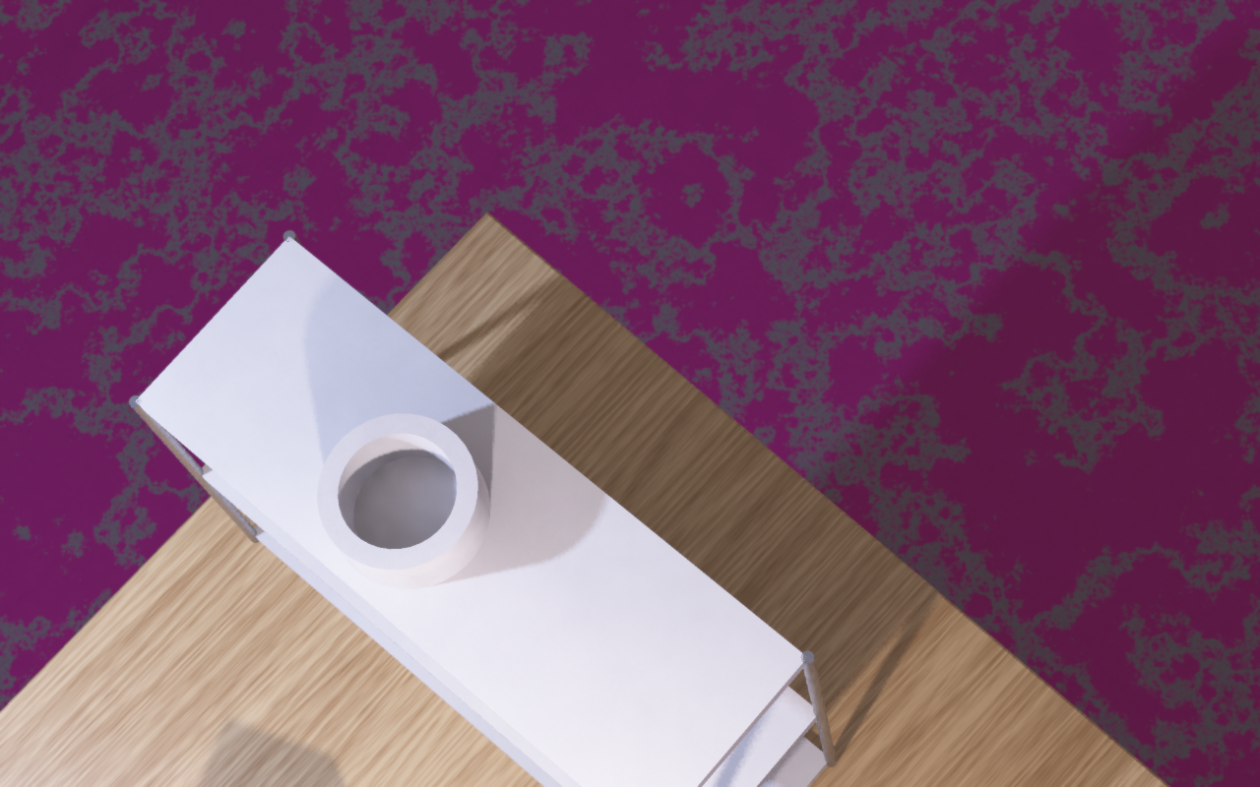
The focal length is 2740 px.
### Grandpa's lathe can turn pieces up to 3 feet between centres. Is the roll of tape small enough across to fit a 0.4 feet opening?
yes

